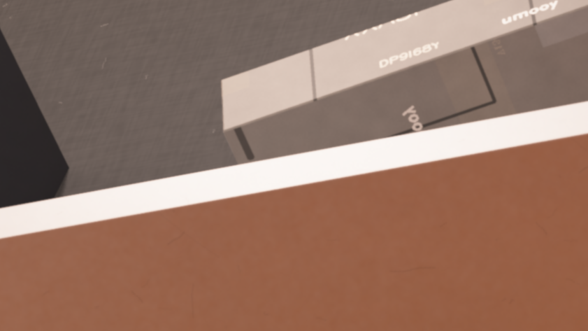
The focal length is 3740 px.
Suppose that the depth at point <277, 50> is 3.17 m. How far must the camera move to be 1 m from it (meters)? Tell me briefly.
Going by the figure you gave, it's 2.17 m.
